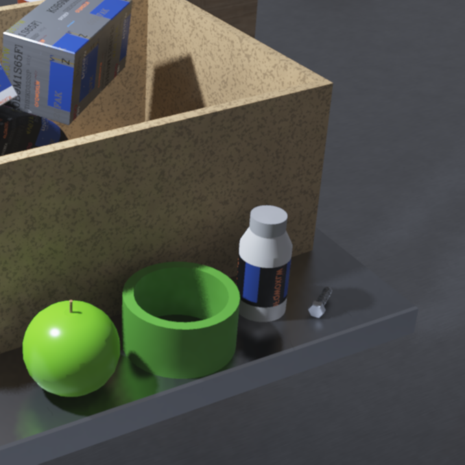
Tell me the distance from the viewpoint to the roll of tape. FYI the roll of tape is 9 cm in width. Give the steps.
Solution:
Real size ≈ 9.0 cm (as stated)
Edges: (122, 318), (237, 321)
Apparent size = √((237 - 122)² + (321 - 318)²) = 115 px
Focal length ≈ 1070 px
Distance = focal length × real size / apparent size = 1070 × 9.0 / 115 = 83.7 cm
